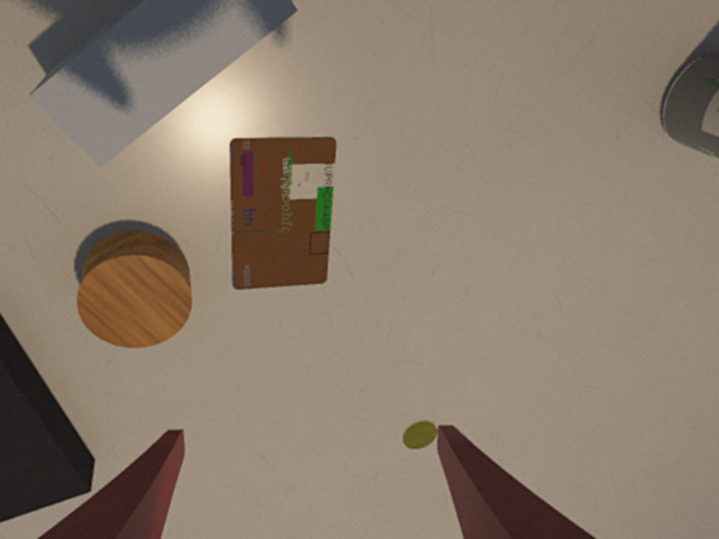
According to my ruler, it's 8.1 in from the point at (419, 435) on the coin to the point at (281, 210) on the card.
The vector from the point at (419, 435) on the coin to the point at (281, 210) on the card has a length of 8.1 in.
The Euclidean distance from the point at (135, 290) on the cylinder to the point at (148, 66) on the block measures 4.3 in.
